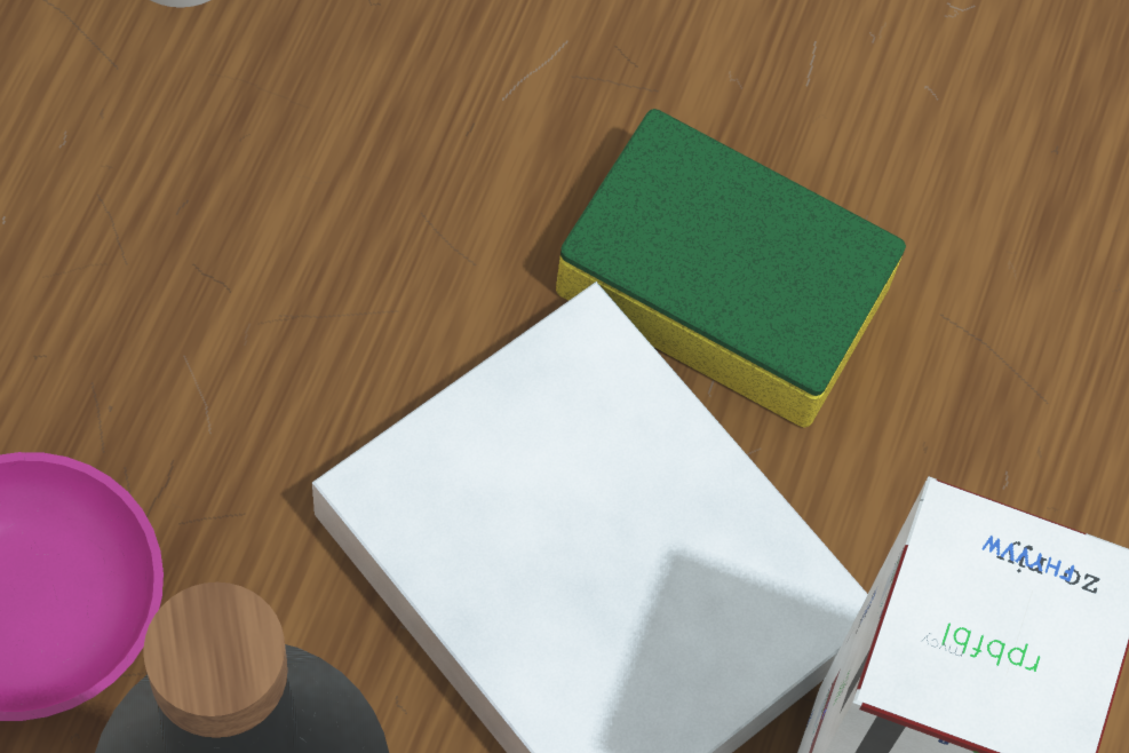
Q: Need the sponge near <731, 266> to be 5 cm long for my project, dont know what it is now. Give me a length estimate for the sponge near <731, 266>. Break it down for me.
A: Distance ≈ 92.1 cm
Endpoints: (595, 193), (860, 337)
Size in pixels = √((860 − 595)² + (337 − 193)²) = 302 px
Focal length ≈ 2680 px
True size = distance × size in pixels / focal length = 92.1 × 302 / 2680 = 10.4 cm
